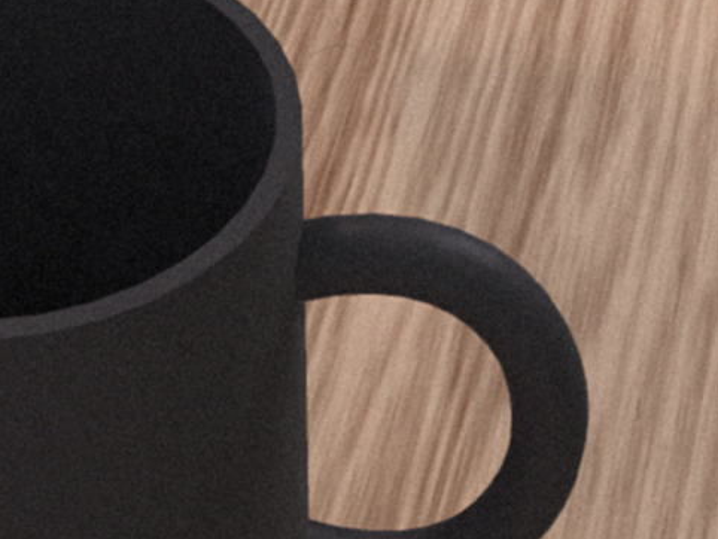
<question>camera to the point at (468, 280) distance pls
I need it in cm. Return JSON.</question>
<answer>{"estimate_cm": 31.9}</answer>
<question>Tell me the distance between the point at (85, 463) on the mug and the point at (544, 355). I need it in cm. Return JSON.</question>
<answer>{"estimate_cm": 6}</answer>
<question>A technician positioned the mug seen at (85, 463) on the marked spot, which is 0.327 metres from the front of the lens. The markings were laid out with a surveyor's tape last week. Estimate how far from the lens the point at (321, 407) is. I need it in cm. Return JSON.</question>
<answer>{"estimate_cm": 44.8}</answer>
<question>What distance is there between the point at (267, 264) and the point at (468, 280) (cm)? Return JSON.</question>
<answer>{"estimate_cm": 2.8}</answer>
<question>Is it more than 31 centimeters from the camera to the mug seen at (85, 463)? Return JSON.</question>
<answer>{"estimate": true}</answer>
